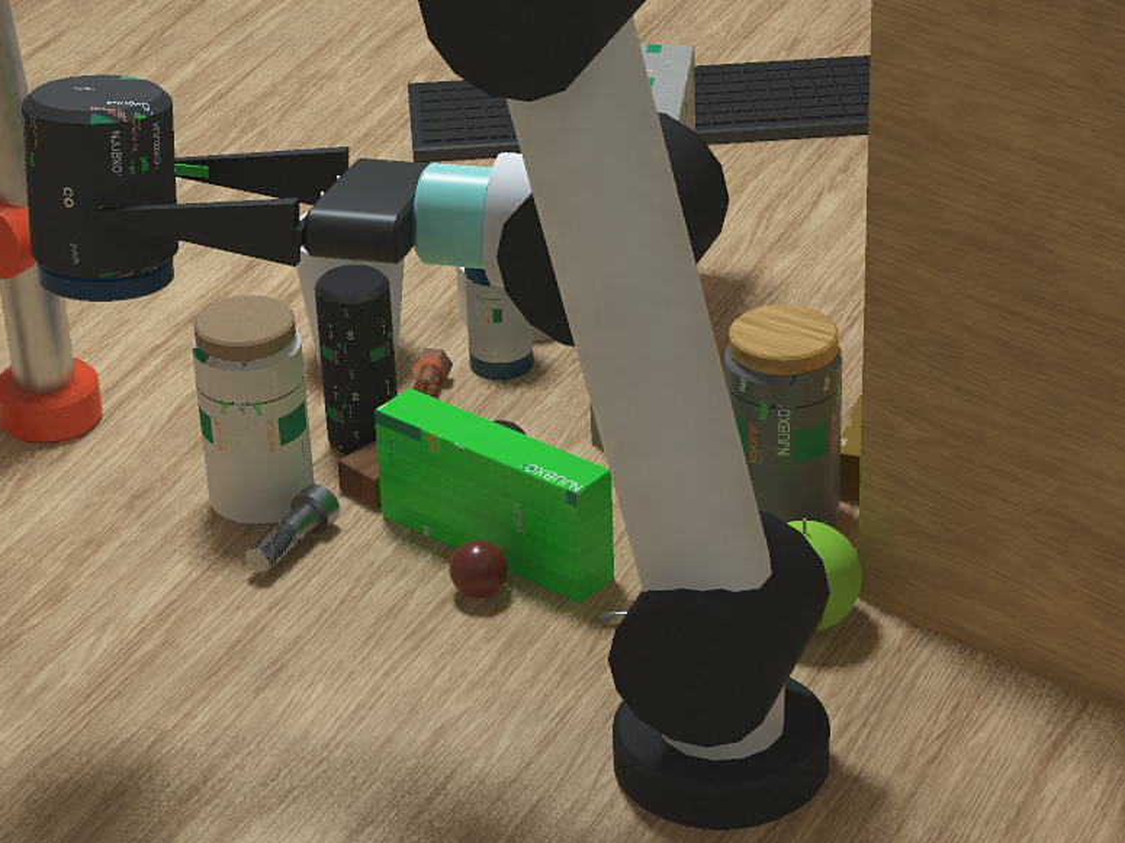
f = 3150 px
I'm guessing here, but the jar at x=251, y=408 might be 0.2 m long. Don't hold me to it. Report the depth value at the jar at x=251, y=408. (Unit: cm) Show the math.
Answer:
Real size ≈ 16.1 cm
Edge pixels: (242, 296), (263, 525)
Size in pixels = √((263 − 242)² + (525 − 296)²) = 230 px
Distance = focal length × real size ÷ size in pixels = 3150 × 16.1 ÷ 230 = 220.5 cm
